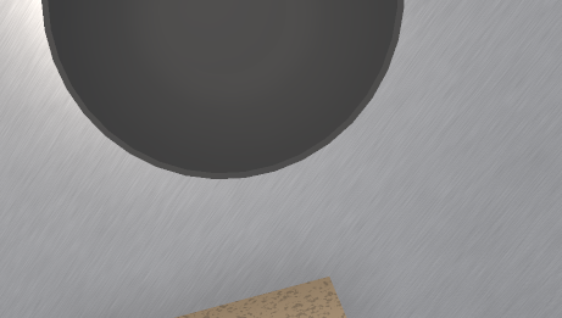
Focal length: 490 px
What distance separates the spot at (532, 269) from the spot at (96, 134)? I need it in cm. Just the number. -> 26.3
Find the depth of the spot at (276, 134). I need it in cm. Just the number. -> 24.8
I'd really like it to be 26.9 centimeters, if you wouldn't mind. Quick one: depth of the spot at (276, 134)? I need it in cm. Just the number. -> 24.8
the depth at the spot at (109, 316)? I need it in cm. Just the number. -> 29.4
